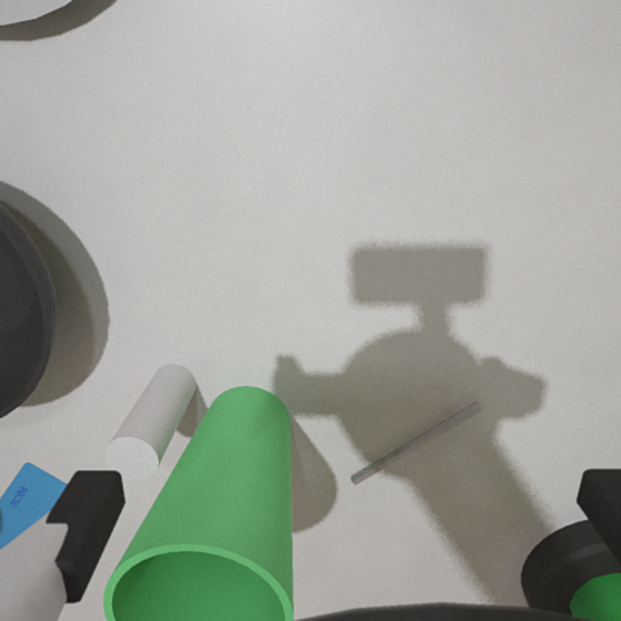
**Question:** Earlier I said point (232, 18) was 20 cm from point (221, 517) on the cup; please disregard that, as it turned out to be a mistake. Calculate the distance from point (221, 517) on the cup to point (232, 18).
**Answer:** Estimated: 19.2 cm.

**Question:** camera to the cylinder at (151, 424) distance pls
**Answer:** Its depth is about 21.8 cm.

